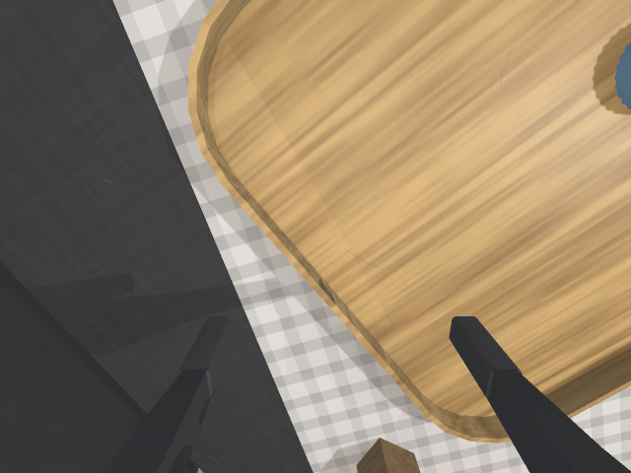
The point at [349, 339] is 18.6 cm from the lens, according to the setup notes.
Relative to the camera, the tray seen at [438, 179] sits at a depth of 15.6 cm.
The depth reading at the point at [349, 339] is 18.6 cm.
